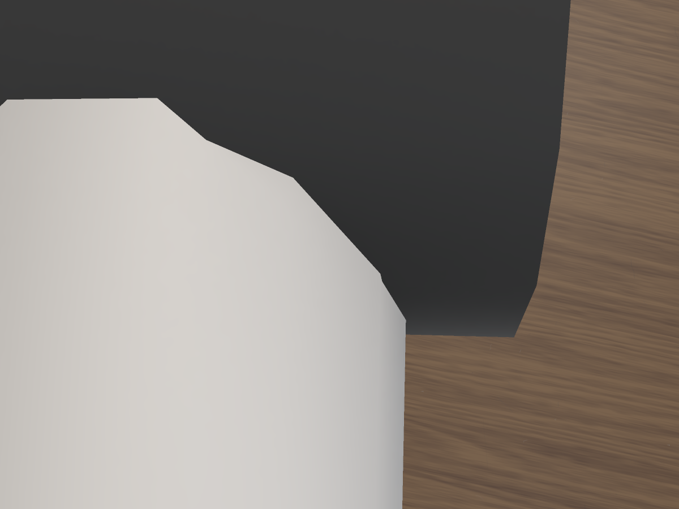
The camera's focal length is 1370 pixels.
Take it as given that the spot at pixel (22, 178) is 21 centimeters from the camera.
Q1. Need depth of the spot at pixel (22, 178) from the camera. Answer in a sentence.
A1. Along the camera's viewing axis, the spot at pixel (22, 178) is 21 centimeters out.

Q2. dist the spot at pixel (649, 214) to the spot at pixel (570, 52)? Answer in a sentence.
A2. The 3D distance between the spot at pixel (649, 214) and the spot at pixel (570, 52) comes to 22.5 centimeters.

